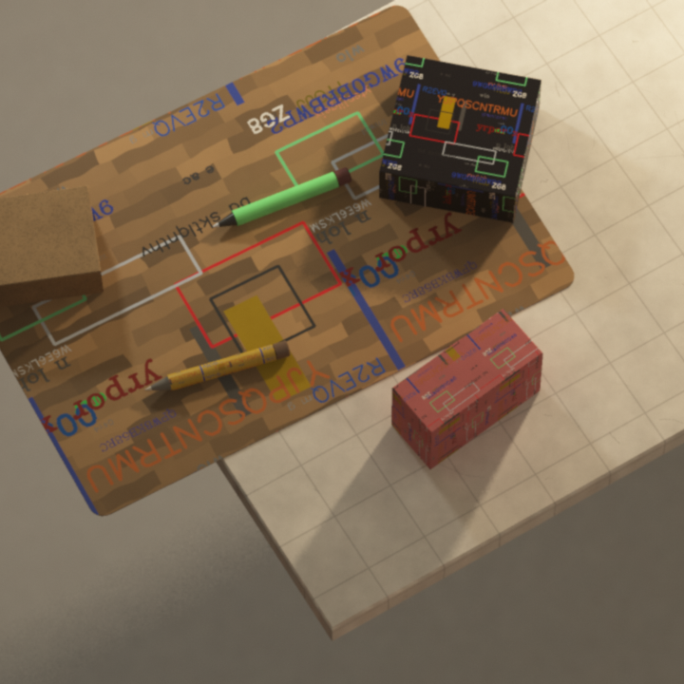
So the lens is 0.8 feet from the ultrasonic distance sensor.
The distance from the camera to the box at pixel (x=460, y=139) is 13 feet.
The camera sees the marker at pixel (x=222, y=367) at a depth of 12.8 feet.
